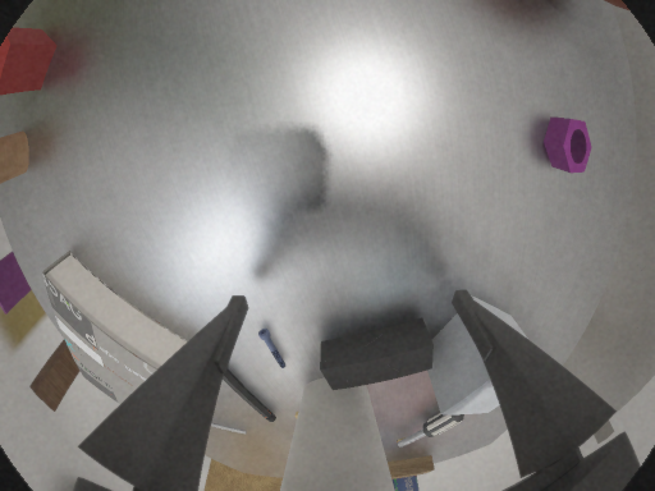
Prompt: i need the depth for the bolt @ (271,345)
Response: 12.1 cm

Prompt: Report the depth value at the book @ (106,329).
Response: 9.4 cm

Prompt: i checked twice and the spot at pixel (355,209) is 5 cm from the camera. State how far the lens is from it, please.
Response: 5 cm

